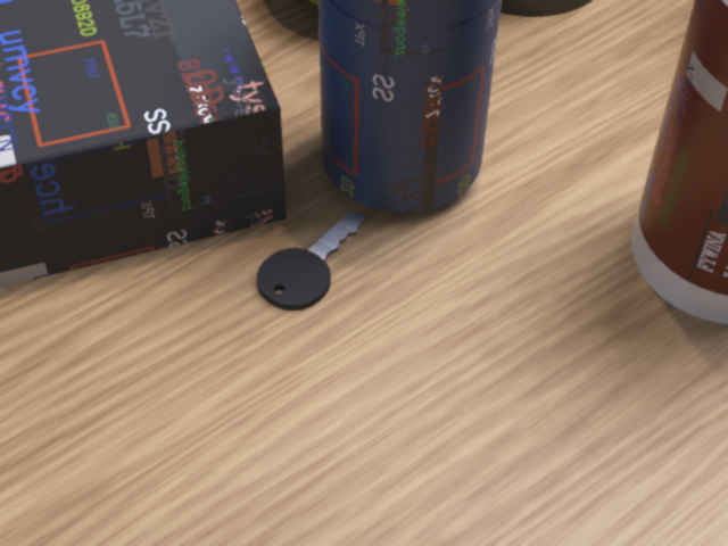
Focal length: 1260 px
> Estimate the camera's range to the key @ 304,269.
approx. 444mm
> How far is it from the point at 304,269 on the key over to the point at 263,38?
approx. 130mm
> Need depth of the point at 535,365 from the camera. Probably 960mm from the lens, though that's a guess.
approx. 423mm
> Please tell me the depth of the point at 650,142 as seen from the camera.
approx. 490mm
